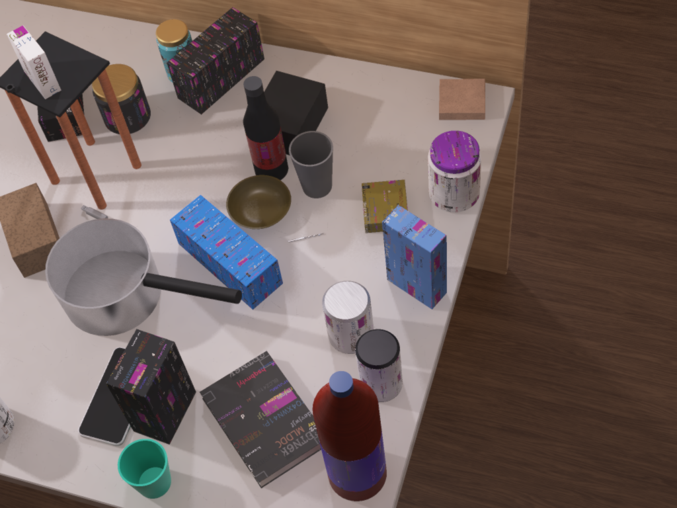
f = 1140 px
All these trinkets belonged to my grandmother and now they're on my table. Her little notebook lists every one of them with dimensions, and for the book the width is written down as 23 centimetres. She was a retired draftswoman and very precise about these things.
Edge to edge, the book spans 23 centimetres.
